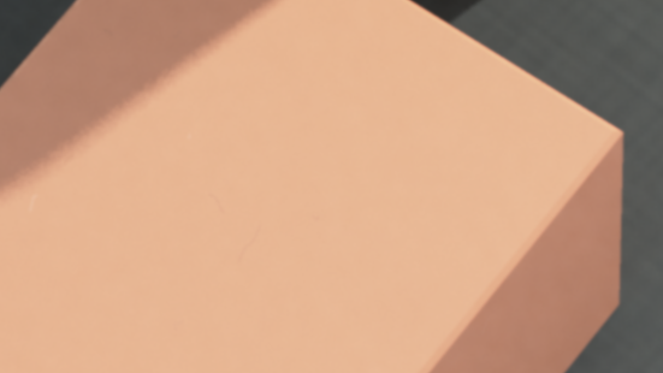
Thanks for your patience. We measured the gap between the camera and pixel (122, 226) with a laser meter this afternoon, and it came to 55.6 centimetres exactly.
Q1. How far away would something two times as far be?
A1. 111.2 centimetres.

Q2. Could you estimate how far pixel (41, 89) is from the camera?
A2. 56.3 centimetres.

